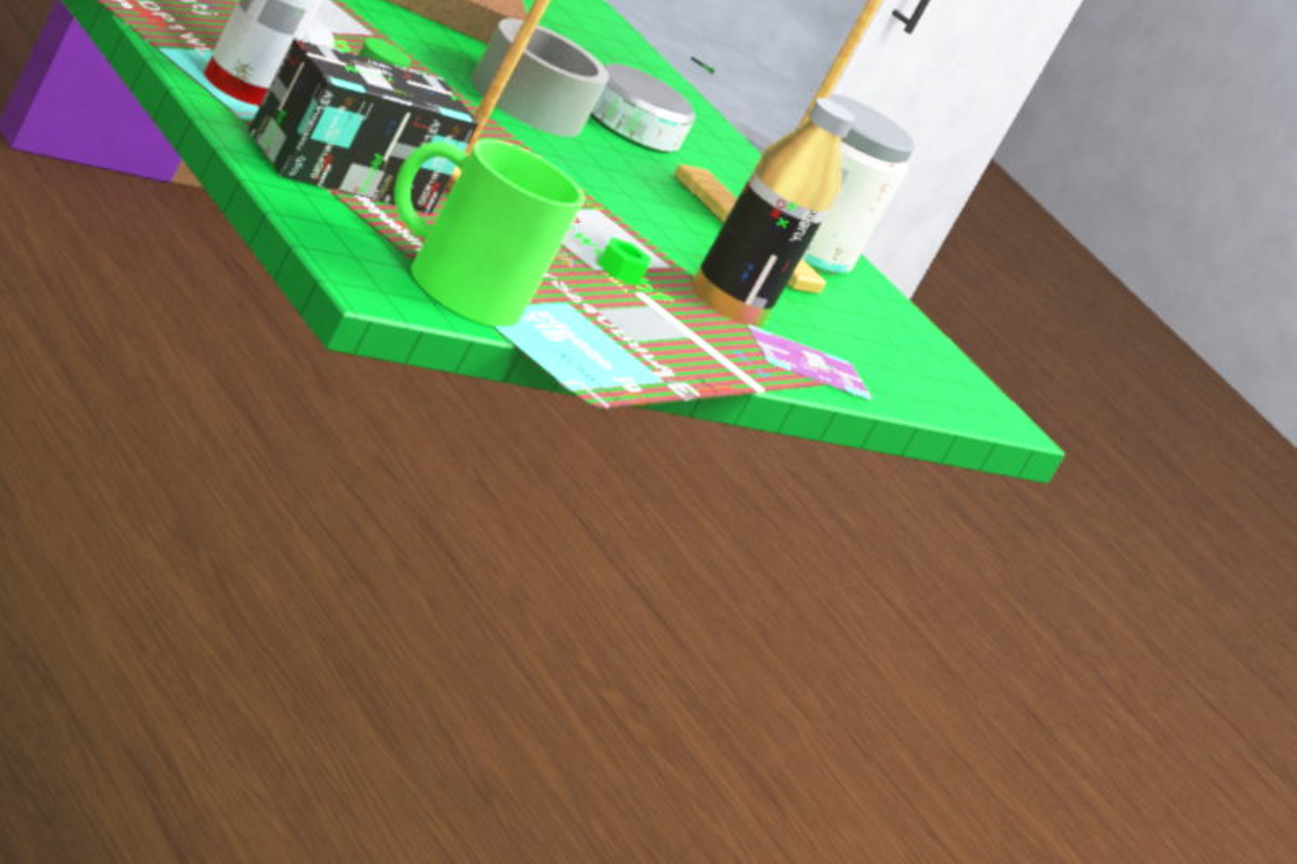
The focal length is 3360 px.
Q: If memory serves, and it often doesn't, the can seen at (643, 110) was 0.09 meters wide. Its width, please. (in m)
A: 0.07
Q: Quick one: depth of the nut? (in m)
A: 2.31
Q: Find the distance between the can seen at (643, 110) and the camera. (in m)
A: 2.6
